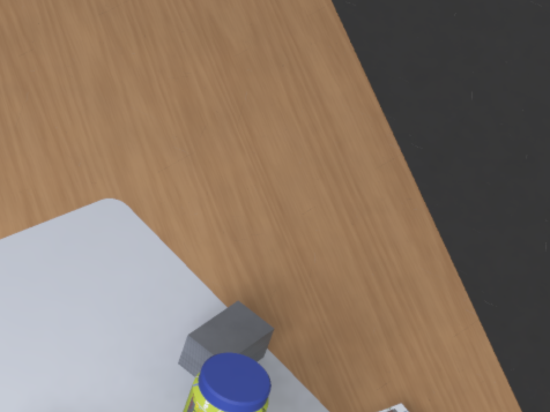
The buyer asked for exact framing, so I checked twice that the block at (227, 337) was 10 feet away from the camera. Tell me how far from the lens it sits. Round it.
10 feet
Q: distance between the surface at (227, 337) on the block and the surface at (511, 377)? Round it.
~6 feet
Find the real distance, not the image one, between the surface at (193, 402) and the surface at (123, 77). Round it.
~2 feet
